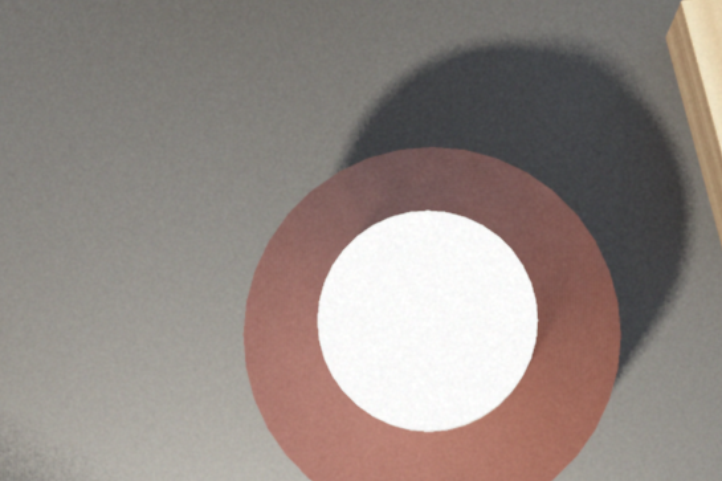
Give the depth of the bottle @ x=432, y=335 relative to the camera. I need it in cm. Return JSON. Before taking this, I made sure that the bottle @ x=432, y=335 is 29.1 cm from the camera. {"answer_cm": 29.1}
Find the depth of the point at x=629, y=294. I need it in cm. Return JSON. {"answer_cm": 38.7}
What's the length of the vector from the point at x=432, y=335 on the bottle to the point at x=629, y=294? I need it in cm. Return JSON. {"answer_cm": 10.1}
